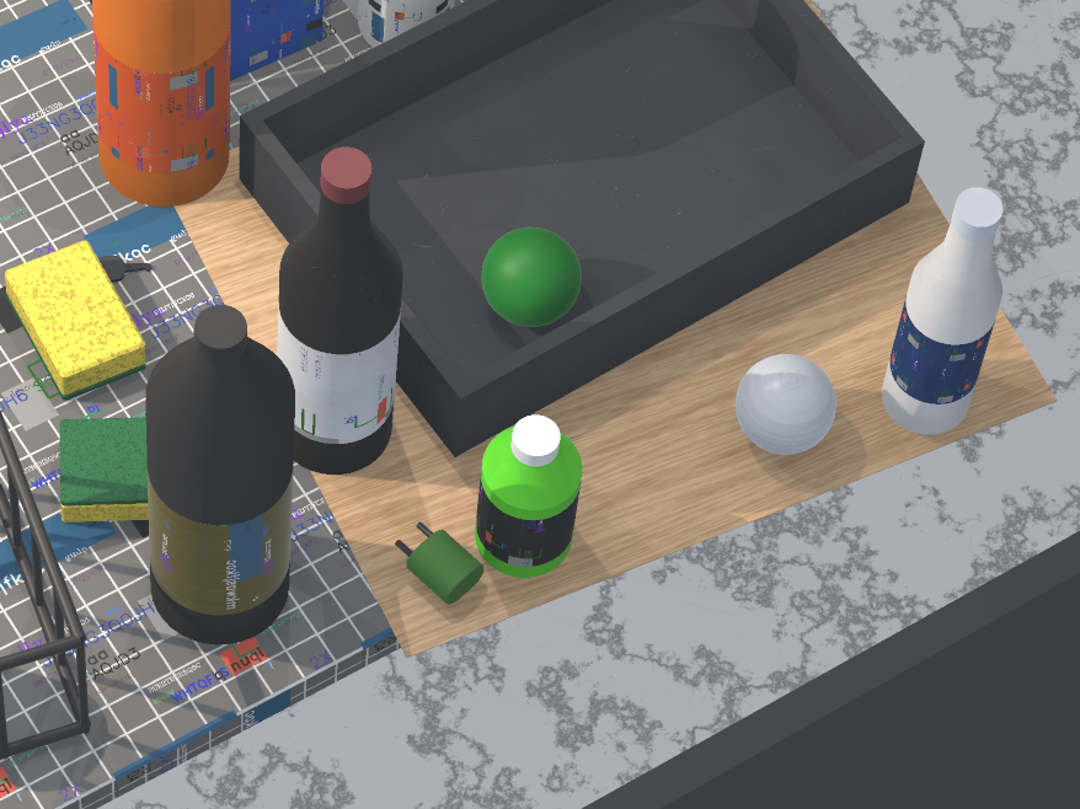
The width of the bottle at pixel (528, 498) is 0.06 m.
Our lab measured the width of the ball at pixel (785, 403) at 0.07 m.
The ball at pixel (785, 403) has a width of 0.07 m.
